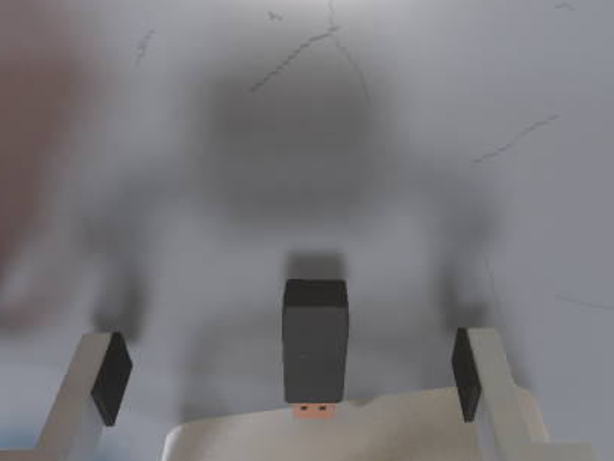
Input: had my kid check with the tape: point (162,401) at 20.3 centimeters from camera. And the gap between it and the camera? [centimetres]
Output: From what you told me, 20.3 centimetres.
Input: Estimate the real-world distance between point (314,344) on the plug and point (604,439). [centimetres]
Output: It comes to 14 centimetres.
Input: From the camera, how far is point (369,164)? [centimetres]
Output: The camera is 13.7 centimetres from point (369,164).
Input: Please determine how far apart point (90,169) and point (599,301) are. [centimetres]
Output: Straight line: 14.8 centimetres.
